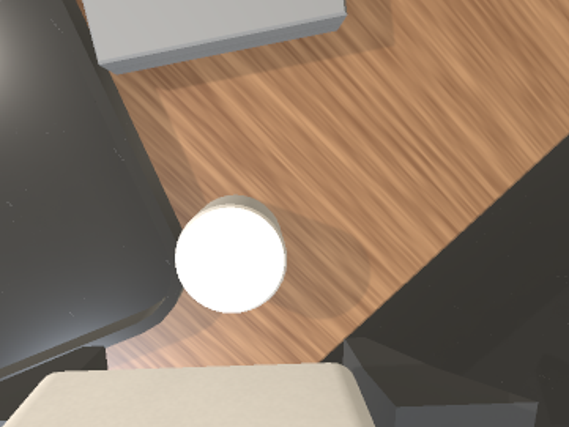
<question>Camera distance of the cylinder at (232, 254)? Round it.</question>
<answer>~22 cm</answer>
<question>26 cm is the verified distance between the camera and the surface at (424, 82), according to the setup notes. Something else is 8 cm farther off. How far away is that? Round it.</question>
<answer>34 cm</answer>
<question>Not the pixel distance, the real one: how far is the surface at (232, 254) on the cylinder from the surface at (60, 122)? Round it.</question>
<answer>~13 cm</answer>
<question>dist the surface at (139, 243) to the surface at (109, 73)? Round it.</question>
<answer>~9 cm</answer>
